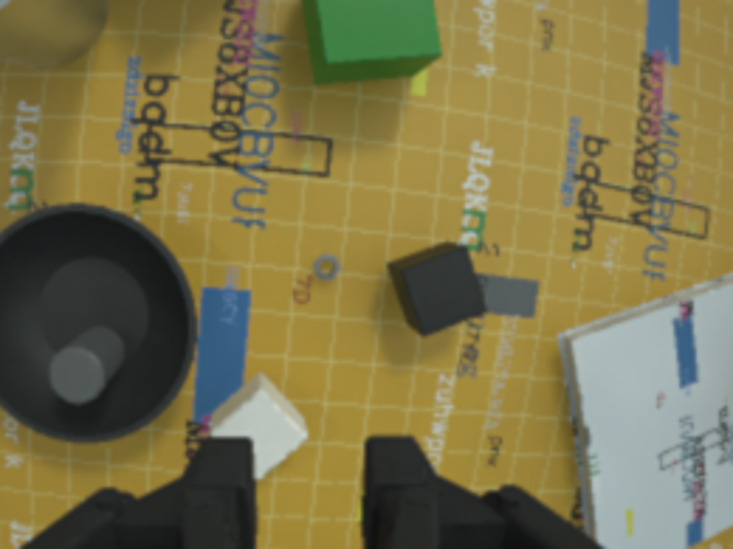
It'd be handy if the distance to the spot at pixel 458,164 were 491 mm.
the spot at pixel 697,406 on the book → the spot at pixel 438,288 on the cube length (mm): 155
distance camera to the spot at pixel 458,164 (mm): 268
